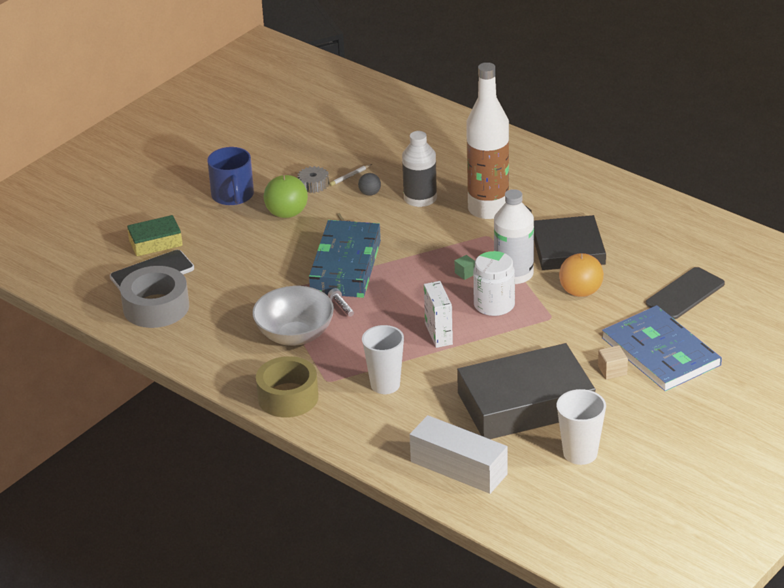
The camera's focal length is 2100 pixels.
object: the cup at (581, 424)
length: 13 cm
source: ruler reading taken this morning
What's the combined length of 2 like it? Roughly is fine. 26 cm
